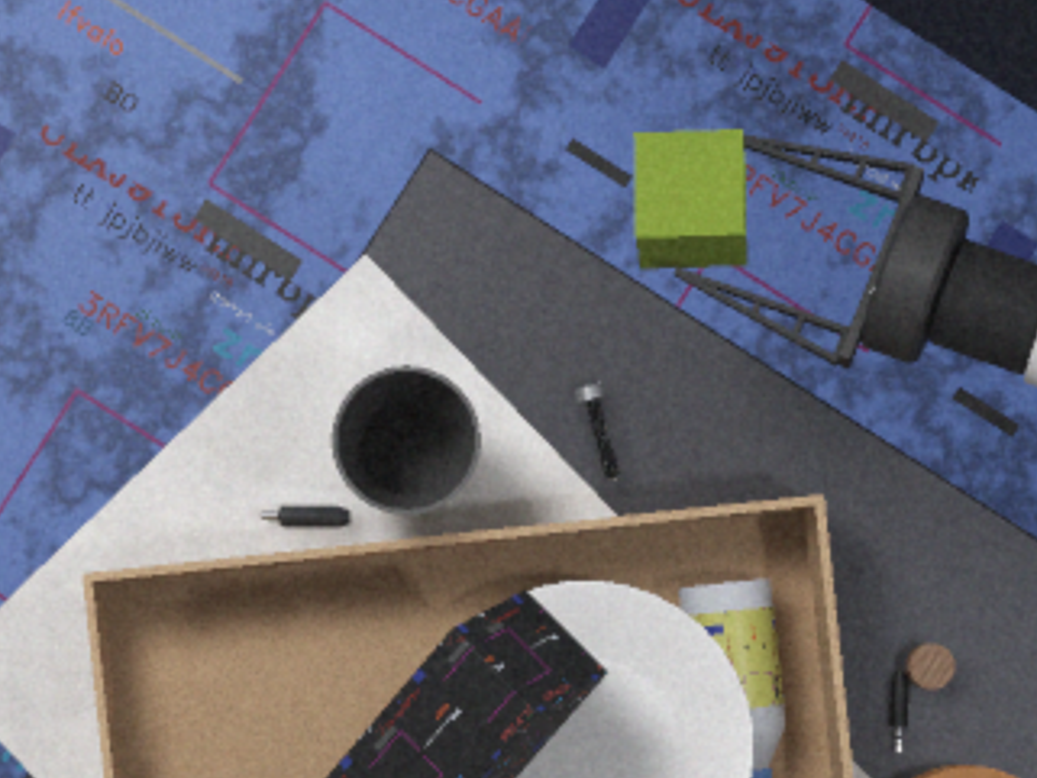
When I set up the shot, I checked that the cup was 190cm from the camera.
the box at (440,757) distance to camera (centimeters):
177
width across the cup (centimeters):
6
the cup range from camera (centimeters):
190
